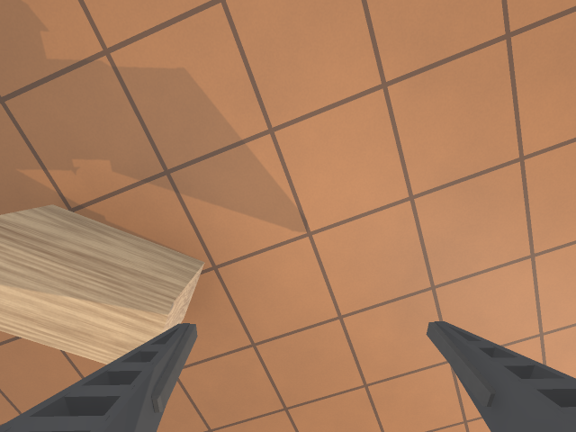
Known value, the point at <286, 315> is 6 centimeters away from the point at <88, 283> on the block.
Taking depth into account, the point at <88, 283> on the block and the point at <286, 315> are 6 centimeters apart.
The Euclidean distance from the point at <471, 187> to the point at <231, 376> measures 11.2 centimeters.
